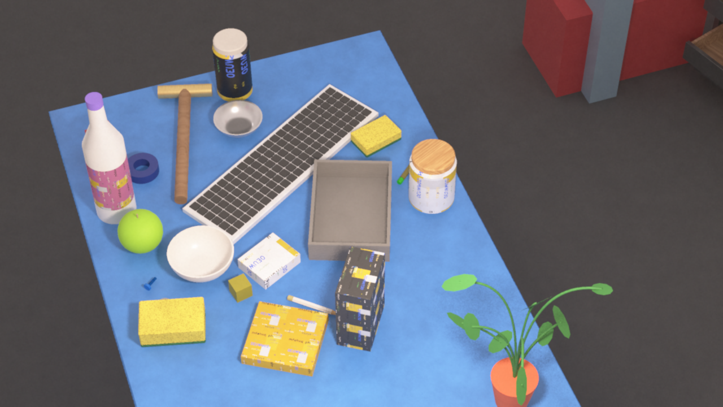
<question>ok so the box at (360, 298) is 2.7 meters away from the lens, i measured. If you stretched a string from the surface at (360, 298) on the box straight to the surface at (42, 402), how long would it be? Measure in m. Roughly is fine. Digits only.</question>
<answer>1.4</answer>
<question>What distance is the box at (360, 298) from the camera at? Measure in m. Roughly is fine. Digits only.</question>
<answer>2.7</answer>
